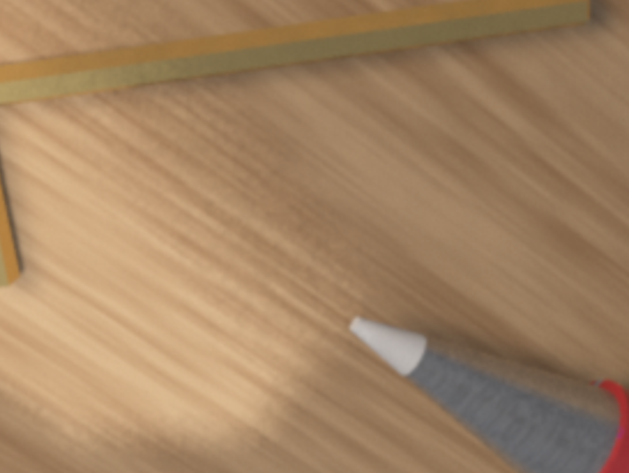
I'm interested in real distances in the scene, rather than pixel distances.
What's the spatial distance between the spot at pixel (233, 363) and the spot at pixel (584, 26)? 5.9 cm
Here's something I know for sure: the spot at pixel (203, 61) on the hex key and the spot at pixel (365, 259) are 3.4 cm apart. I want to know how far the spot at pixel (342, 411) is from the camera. 21.4 cm
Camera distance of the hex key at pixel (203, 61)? 18.6 cm
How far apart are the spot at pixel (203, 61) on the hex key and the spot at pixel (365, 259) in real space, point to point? 3.4 cm
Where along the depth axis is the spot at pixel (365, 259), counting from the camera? 20.4 cm
